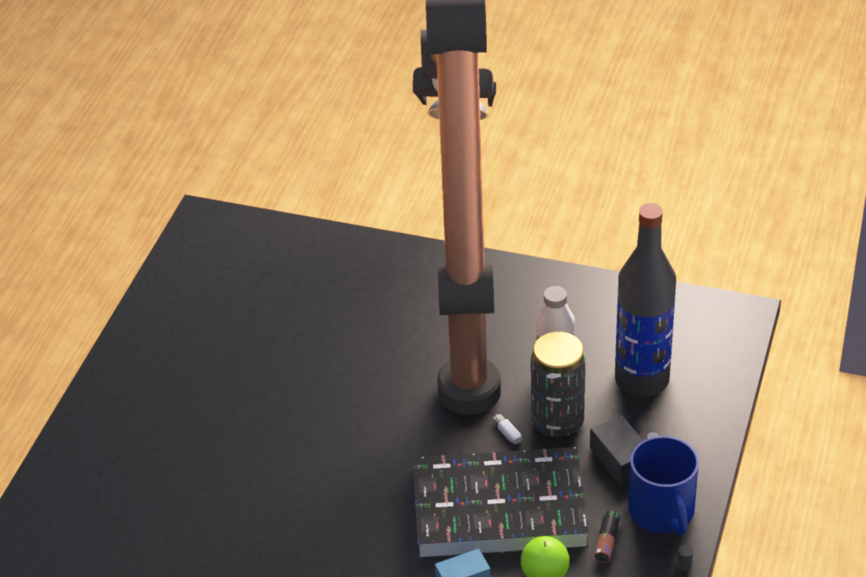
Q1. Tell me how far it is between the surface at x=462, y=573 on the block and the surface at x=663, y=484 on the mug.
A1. ~0.31 m.

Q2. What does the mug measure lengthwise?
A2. ~0.12 m.

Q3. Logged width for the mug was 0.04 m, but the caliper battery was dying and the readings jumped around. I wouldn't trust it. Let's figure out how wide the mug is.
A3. ~0.08 m.

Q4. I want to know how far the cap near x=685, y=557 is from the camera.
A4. ~2.43 m.

